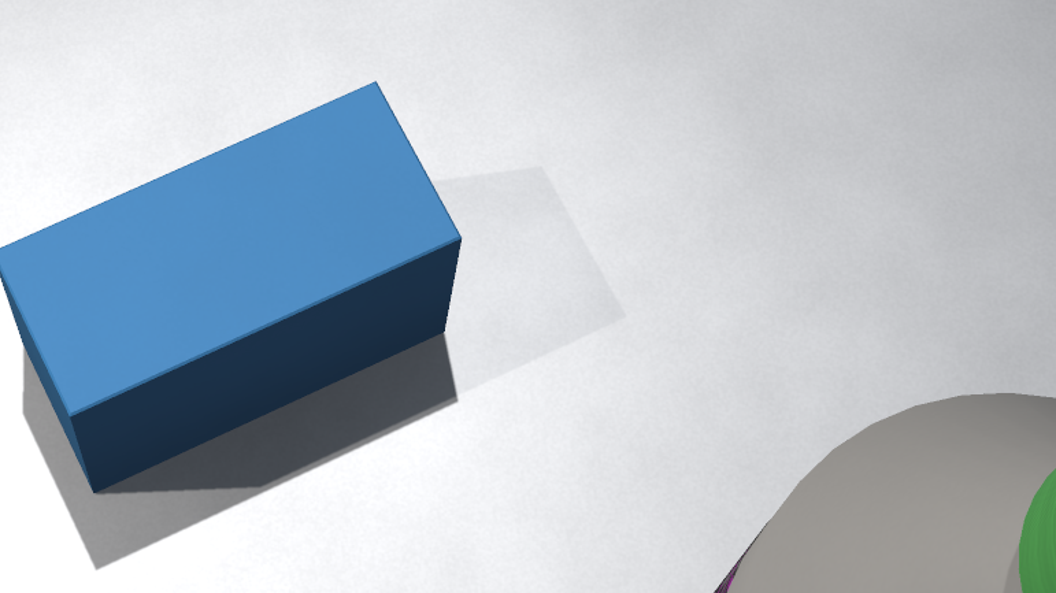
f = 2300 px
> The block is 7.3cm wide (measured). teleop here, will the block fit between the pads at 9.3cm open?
yes
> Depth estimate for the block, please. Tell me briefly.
Depth: 37.9cm.
